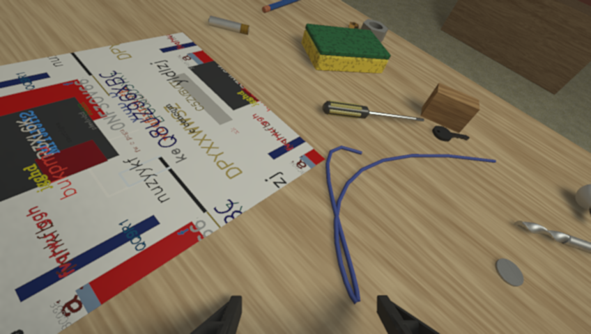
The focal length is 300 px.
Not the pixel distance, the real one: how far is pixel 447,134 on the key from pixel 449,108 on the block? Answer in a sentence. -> The direct distance between pixel 447,134 on the key and pixel 449,108 on the block works out to 27 millimeters.
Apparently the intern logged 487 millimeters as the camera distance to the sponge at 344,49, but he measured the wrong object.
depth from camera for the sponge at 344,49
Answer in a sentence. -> Seen from the camera, the sponge at 344,49 lies at a depth of 324 millimeters.
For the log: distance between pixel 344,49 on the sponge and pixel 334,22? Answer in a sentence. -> Measured in 3D, the distance from pixel 344,49 on the sponge to pixel 334,22 is 127 millimeters.
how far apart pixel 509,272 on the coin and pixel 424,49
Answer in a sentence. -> As the crow flies, pixel 509,272 on the coin to pixel 424,49 is 2069 millimeters.
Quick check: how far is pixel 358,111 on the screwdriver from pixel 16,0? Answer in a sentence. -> The segment joining pixel 358,111 on the screwdriver and pixel 16,0 has a length of 342 millimeters.
